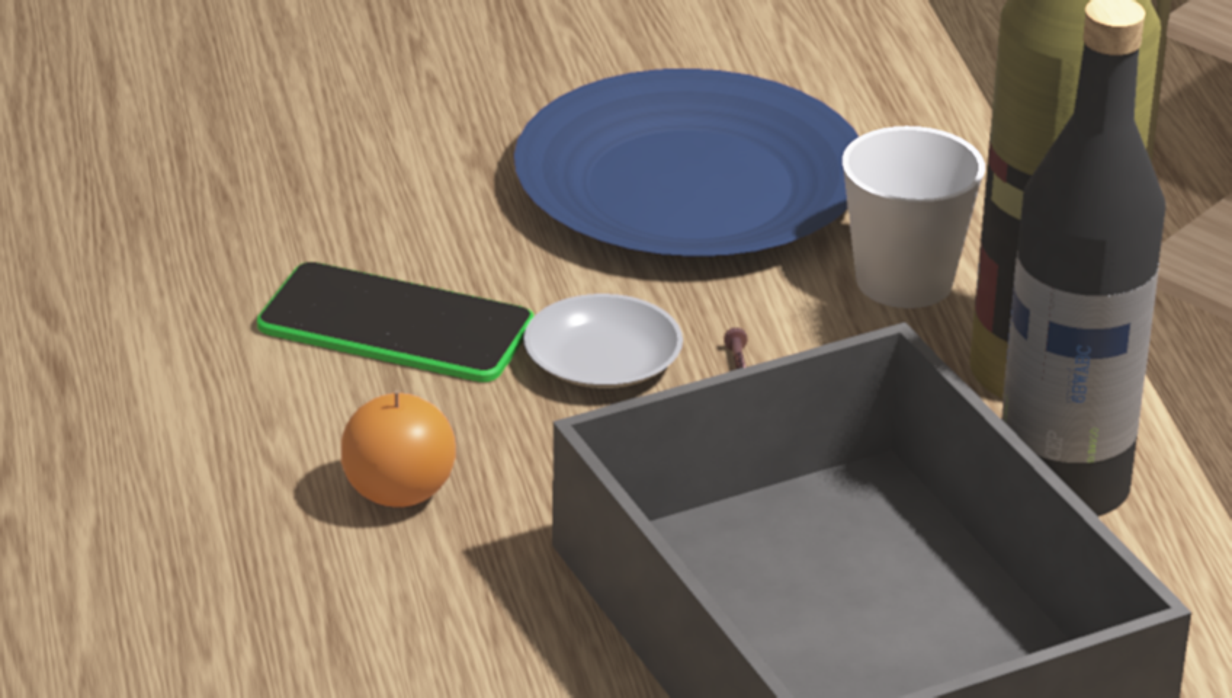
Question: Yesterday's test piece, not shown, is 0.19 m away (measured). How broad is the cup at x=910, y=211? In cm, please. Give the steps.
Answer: Depth ≈ 208.9 cm
Edge pixels: (847, 200), (966, 232)
Size in pixels = √((966 − 847)² + (232 − 200)²) = 123 px
Focal length ≈ 3520 px
True size = depth × size in pixels / focal length = 208.9 × 123 / 3520 = 7.3 cm
